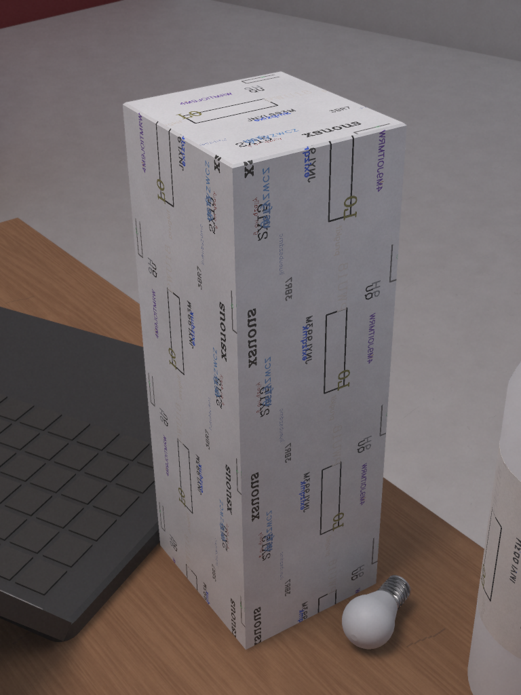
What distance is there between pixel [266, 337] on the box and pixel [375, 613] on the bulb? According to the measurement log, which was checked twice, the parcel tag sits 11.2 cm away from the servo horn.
13.5 cm
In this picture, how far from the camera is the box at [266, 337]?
34.5 cm
